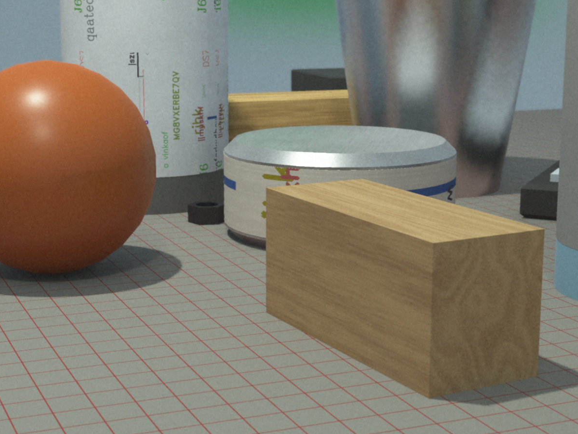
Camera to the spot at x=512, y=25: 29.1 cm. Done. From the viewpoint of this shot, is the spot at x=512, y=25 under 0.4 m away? Yes.
